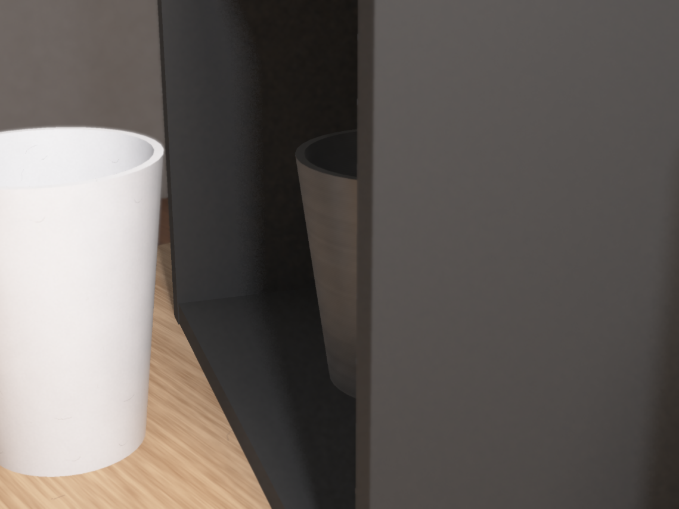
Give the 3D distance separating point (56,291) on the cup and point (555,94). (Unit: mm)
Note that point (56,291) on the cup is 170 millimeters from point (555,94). 170
